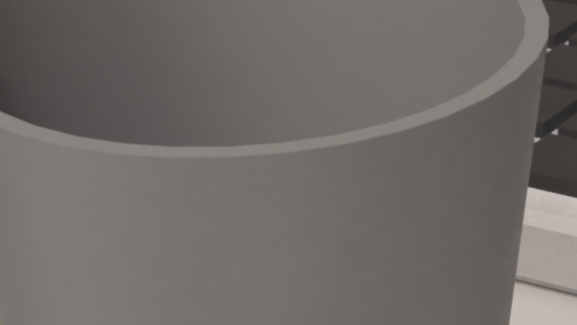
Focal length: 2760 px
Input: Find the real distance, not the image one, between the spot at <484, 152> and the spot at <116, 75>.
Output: Just about 7.2 centimeters.
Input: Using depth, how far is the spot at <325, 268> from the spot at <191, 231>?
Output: Roughly 1.7 centimeters.
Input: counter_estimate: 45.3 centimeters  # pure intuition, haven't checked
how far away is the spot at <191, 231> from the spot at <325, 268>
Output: Straight line: 1.7 centimeters.
